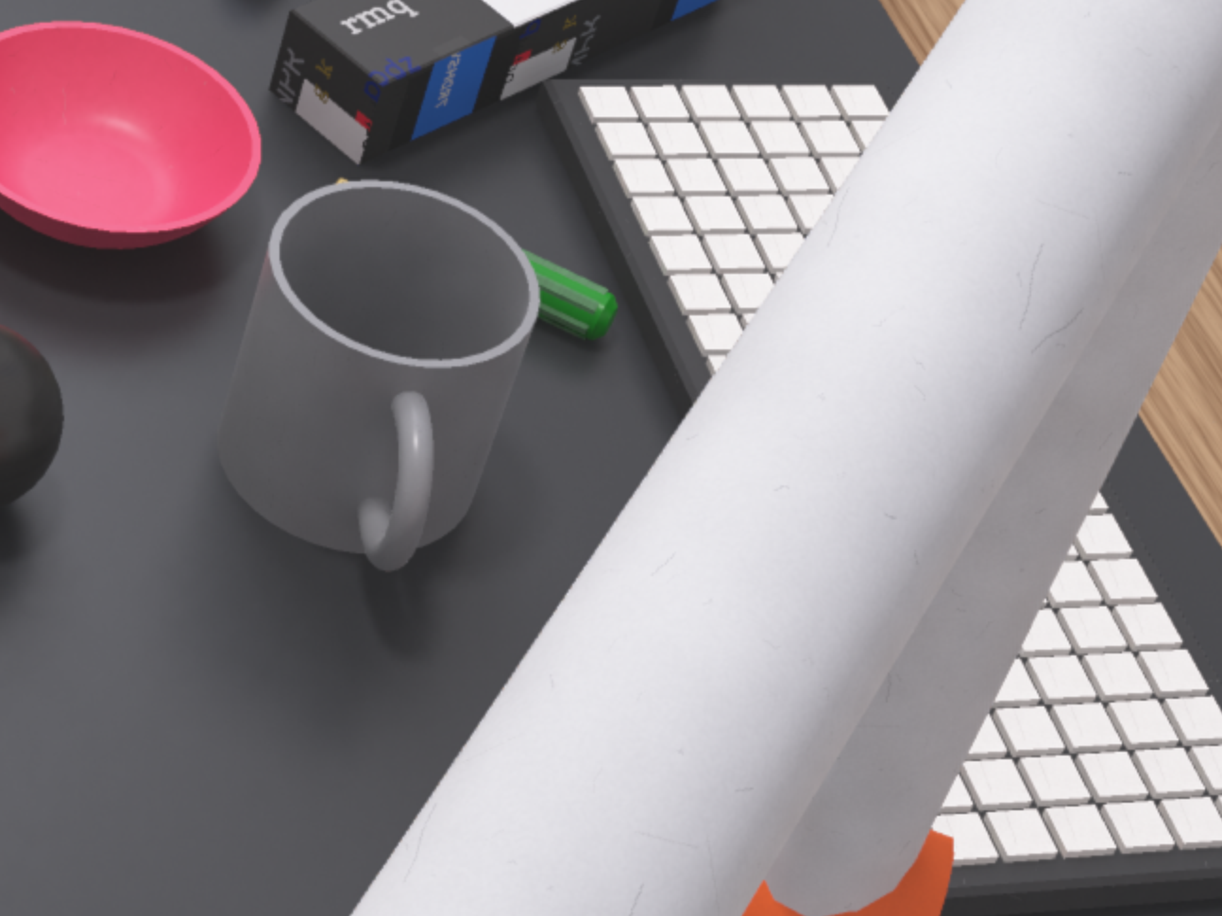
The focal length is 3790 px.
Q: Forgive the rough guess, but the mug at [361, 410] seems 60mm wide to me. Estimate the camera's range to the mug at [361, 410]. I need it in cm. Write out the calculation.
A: Real span ≈ 7.8 cm
Edges: (248, 324), (501, 413)
Apparent span = √((501 − 248)² + (413 − 324)²) = 268 px
Depth = focal length × real span ÷ apparent span = 3790 × 7.8 ÷ 268 = 110.3 cm
